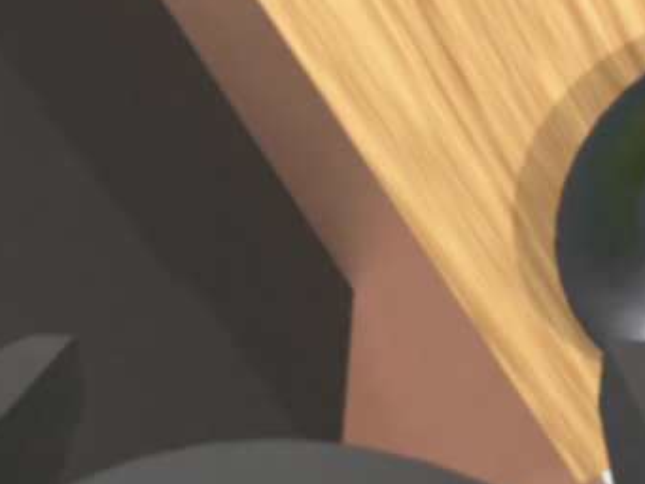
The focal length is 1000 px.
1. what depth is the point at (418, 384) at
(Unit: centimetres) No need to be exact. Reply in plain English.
Along the camera's viewing axis, the point at (418, 384) is 152 cm out.
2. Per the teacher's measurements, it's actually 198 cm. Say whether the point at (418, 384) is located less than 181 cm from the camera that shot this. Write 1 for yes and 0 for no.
0
